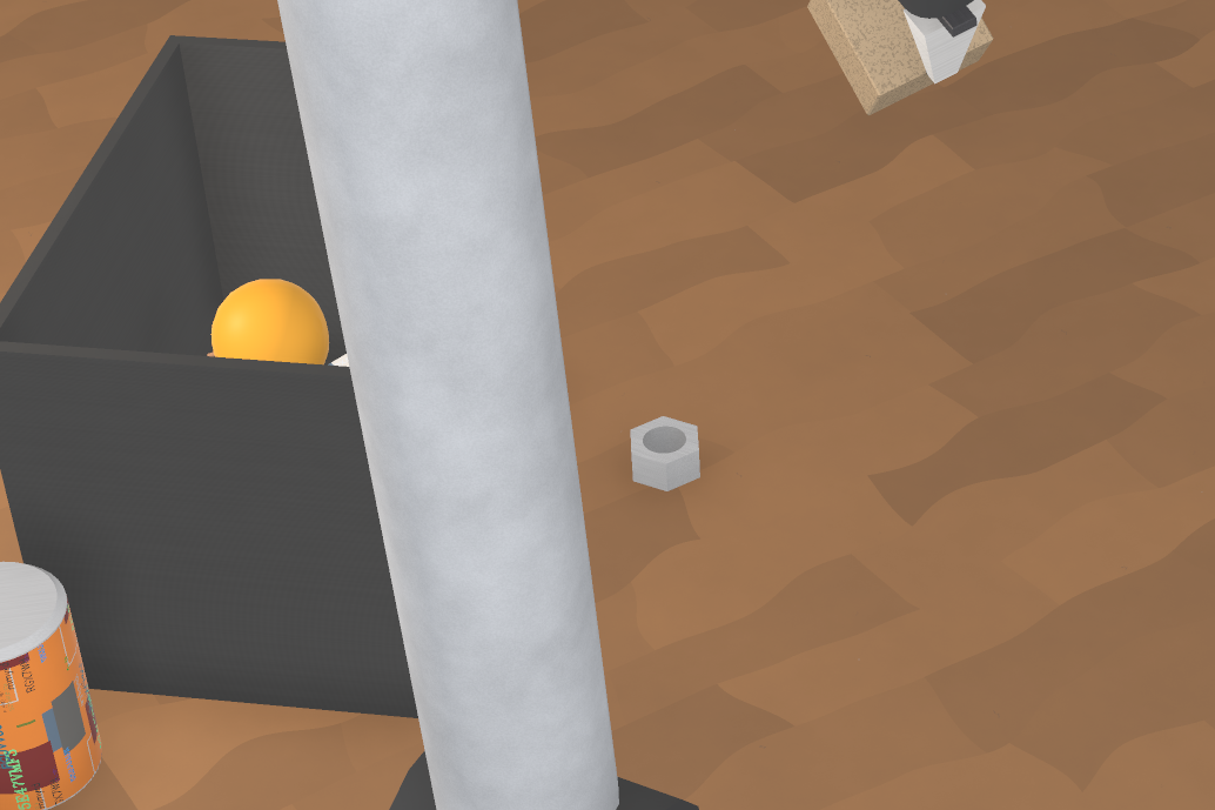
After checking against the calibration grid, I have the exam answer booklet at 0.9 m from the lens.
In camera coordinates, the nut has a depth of 1.6 m.
